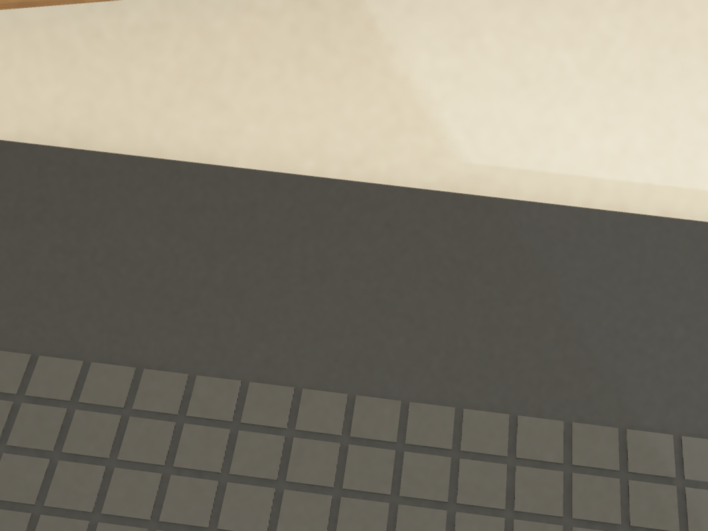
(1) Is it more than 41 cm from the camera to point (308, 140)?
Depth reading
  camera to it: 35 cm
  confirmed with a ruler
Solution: nope
